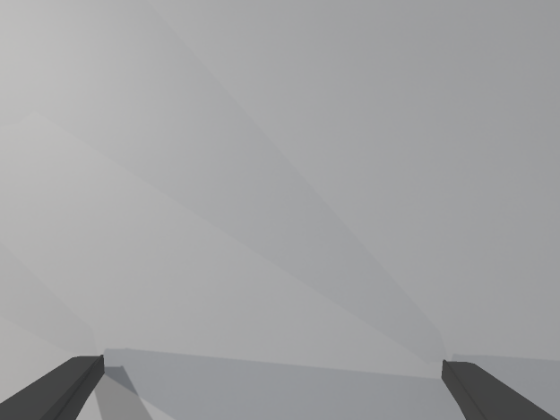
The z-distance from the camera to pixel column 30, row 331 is 11.3 cm.
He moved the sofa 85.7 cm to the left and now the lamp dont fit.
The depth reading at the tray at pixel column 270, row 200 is 12 cm.
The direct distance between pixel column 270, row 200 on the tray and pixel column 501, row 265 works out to 5.9 cm.
